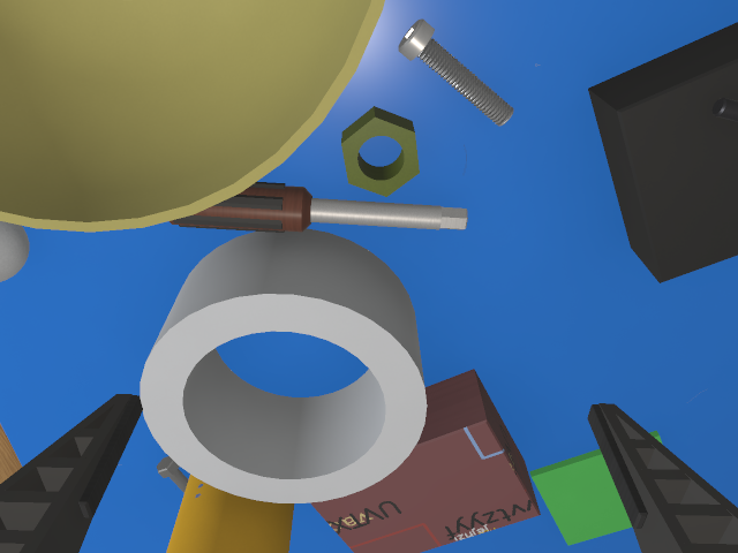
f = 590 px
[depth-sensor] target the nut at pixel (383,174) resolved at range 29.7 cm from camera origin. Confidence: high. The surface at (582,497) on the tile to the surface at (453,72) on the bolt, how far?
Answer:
33.4 cm
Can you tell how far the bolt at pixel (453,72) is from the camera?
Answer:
27 cm
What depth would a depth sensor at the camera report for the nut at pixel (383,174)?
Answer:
29.7 cm
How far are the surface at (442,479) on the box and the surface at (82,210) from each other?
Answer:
25.9 cm
